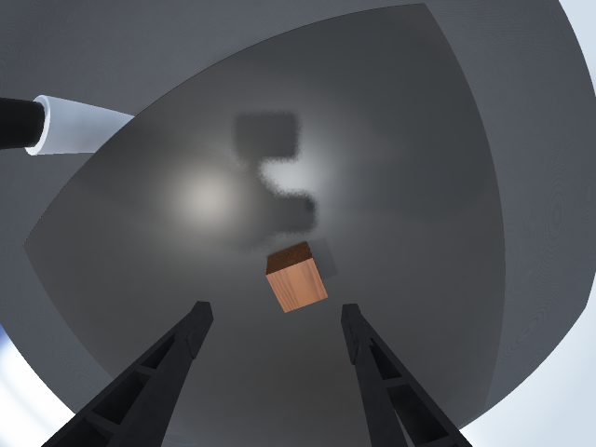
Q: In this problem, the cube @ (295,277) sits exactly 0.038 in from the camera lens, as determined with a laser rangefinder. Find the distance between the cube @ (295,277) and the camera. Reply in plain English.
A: I think there's been a mix-up: it looks like 8.5 in, not 0.038 in.
